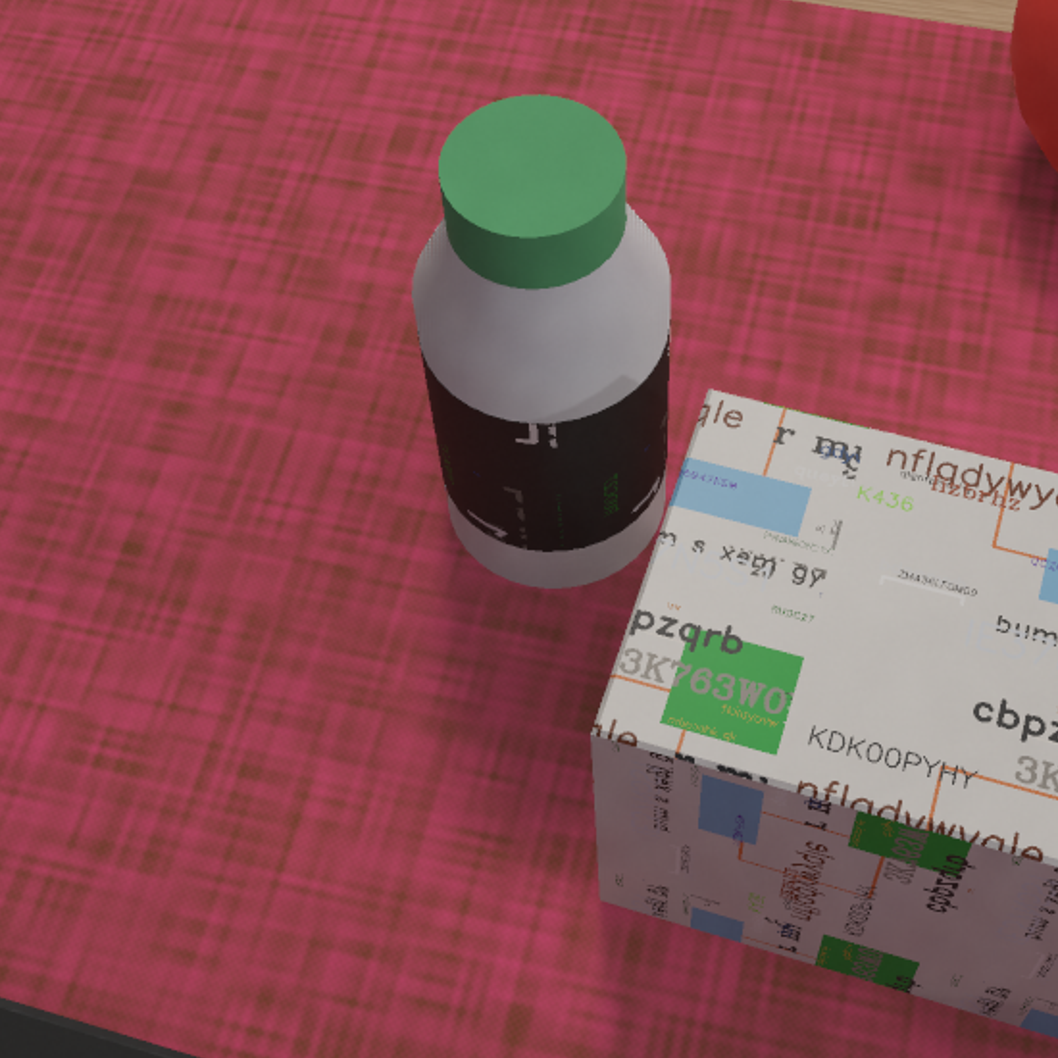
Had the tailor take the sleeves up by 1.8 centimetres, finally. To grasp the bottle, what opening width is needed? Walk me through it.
Distance from the camera ≈ 31.1 cm
Opposite edges: (420, 341), (668, 341)
Size in pixels = 668 − 420 = 248 px
Focal length ≈ 1810 px
Real size = distance from the camera × size in pixels ÷ focal length = 31.1 × 248 ÷ 1810 = 4.3 cm
